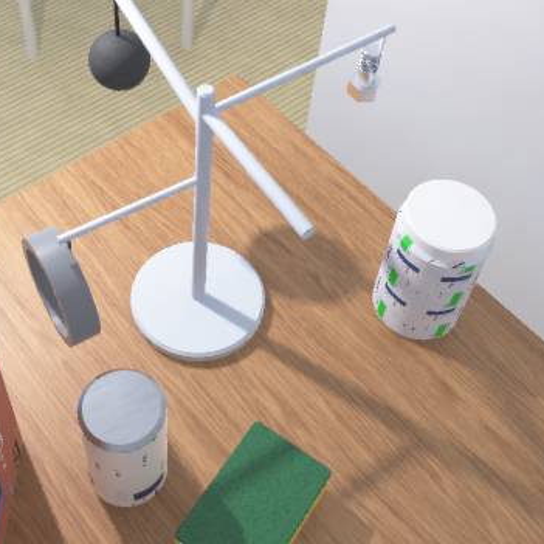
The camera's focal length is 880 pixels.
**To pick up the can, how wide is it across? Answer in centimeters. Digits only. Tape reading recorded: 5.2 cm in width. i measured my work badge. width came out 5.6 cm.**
5.2

